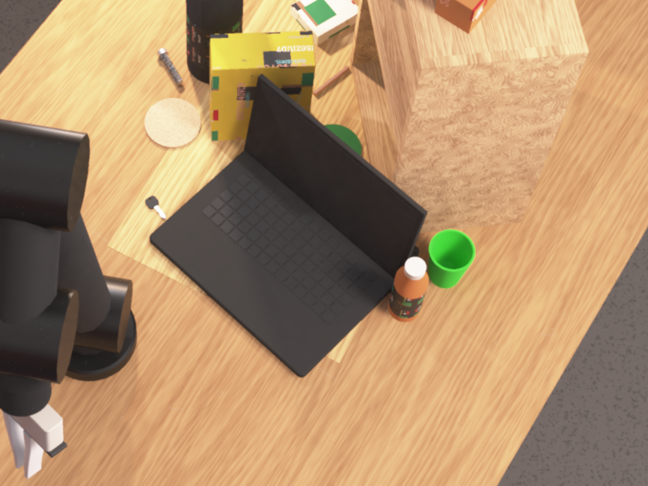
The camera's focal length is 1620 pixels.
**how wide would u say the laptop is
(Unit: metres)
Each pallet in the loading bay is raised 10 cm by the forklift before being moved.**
0.32 m

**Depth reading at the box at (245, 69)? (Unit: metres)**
2.36 m

